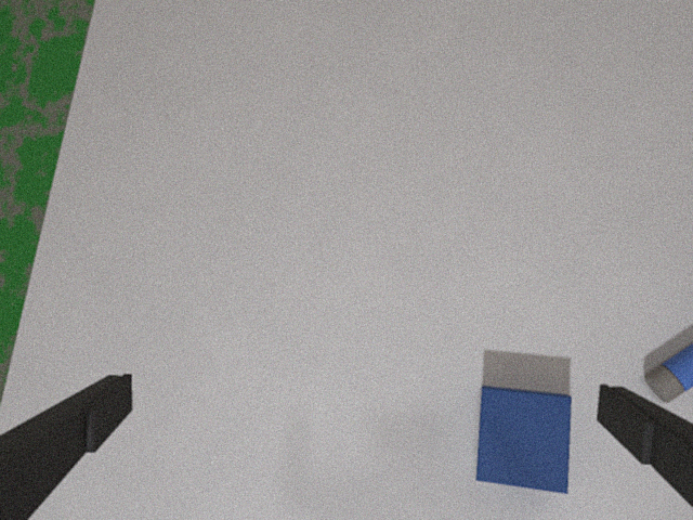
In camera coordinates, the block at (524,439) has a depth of 0.33 meters.
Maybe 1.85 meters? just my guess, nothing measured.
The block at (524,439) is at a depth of 0.33 meters.
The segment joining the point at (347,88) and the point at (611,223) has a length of 0.2 meters.
